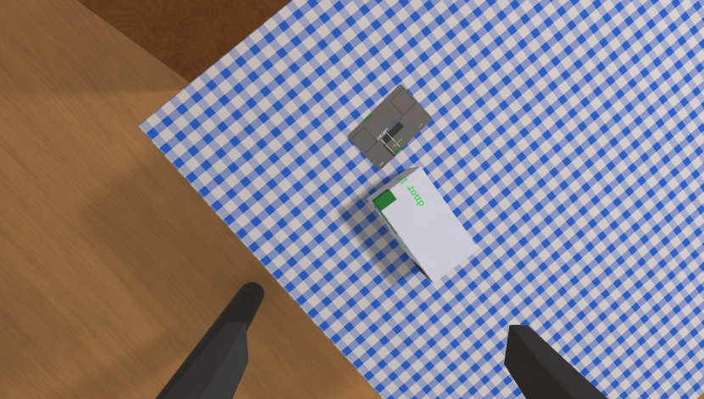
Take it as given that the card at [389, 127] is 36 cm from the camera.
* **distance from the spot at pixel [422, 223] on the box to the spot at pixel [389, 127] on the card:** 11.2 cm
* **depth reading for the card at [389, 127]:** 36 cm
